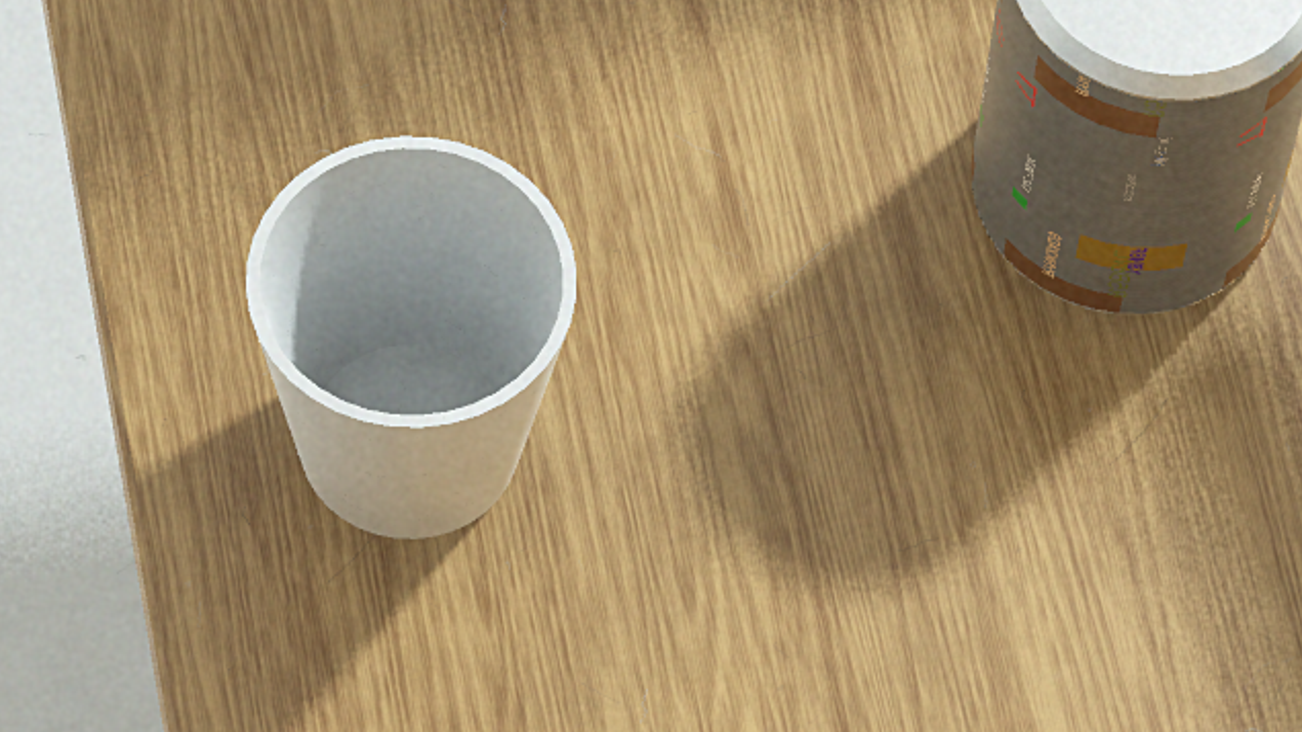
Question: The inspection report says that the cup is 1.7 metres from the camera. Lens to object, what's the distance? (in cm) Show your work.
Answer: Distance from the camera = 170.0 cm (from the question)
No estimate is needed, so the answer is 170.0 cm.
